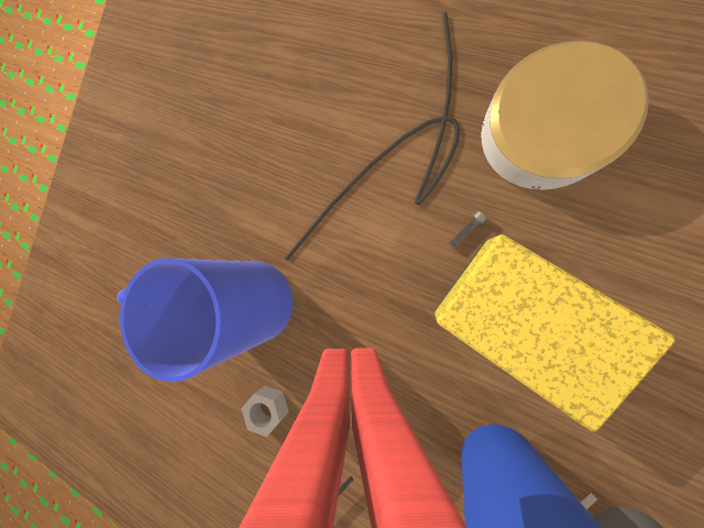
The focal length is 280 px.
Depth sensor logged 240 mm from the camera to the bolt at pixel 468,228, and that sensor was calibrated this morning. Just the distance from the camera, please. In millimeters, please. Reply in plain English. 240 millimeters from the camera.
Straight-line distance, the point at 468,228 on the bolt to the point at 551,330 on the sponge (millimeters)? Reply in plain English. Straight line: 98 millimeters.
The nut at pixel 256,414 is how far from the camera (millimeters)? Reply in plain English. It's 285 millimeters away.
